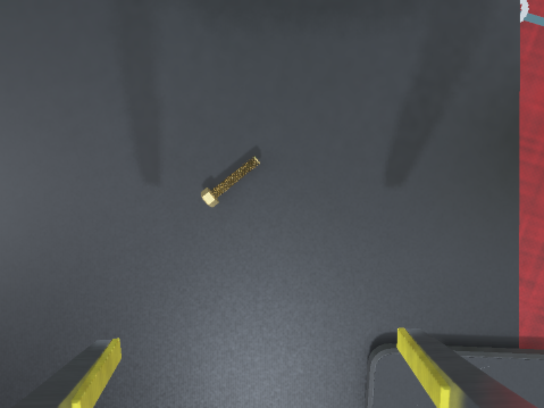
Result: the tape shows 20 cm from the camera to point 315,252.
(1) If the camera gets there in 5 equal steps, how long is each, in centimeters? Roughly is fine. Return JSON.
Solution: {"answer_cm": 4}
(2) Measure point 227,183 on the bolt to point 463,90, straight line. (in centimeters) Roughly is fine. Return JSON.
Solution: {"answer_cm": 12}
